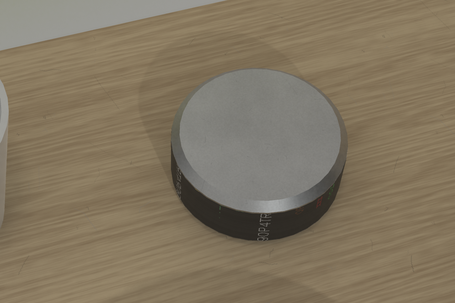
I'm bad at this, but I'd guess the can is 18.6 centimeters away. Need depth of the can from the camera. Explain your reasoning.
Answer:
Physical size ≈ 8.3 cm
Opposite edges: (171, 154), (346, 154)
Apparent size = 346 - 171 = 175 px
Focal length ≈ 1010 px
Depth = focal length · physical size / apparent size = 1010 · 8.3 / 175 = 47.9 cm
